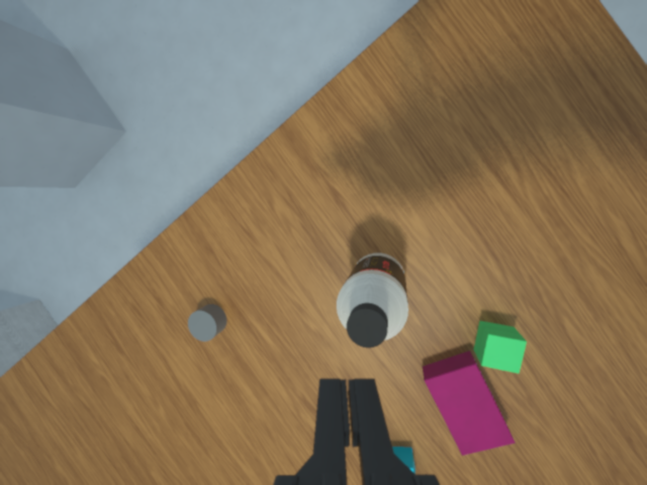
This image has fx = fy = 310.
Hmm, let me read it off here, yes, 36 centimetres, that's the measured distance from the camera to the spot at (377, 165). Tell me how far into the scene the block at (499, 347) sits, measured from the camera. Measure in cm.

32.4 centimetres

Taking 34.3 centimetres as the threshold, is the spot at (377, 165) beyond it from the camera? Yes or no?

Yes

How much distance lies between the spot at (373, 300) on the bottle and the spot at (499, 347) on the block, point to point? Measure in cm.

17 centimetres

